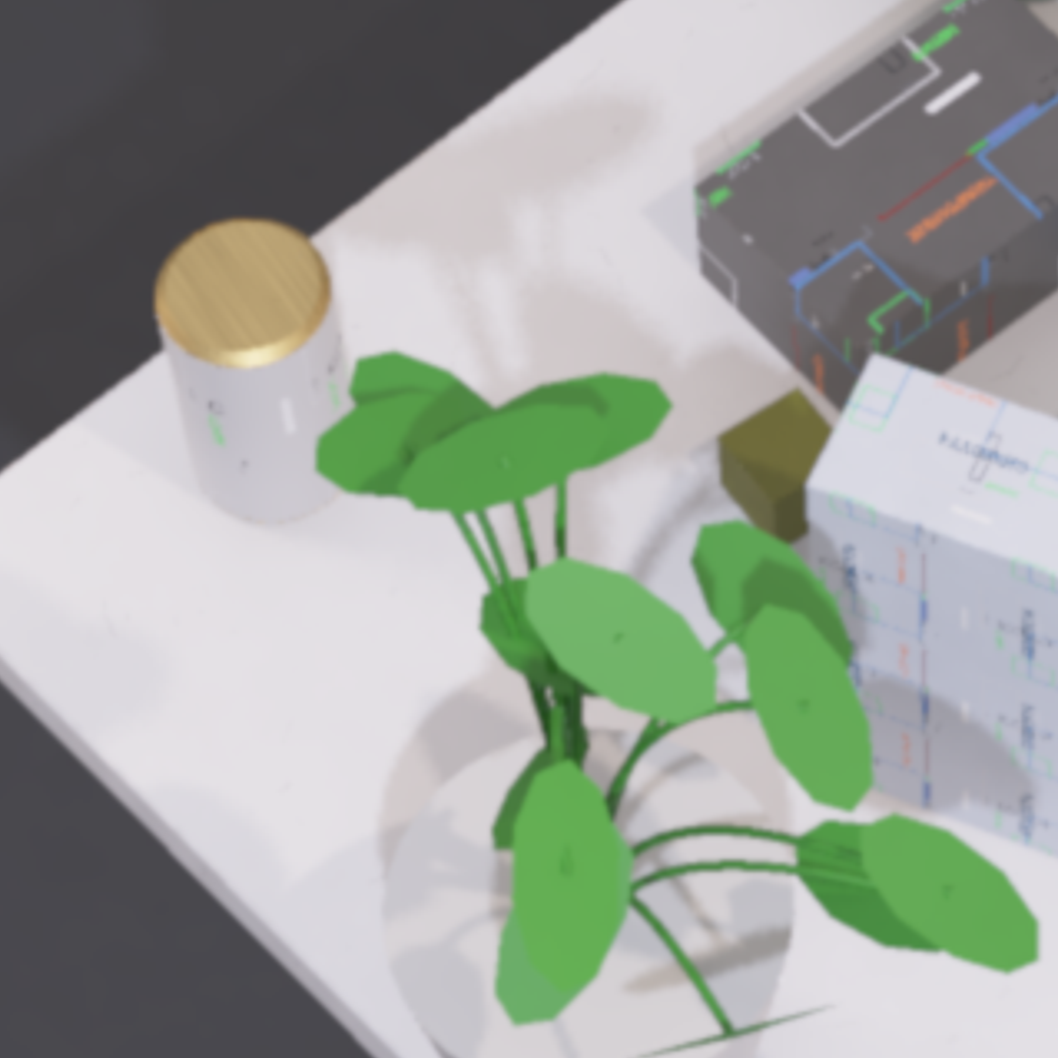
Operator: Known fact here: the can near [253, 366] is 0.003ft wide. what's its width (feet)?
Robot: Roughly 0.2ft. The 0.003ft figure must have the wrong number or unit.
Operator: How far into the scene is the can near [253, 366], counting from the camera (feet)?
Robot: Approximately 7.4ft.
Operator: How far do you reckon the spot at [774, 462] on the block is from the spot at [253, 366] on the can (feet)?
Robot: 0.7ft
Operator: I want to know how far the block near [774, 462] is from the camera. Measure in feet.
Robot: Somewhere near 7.7ft.
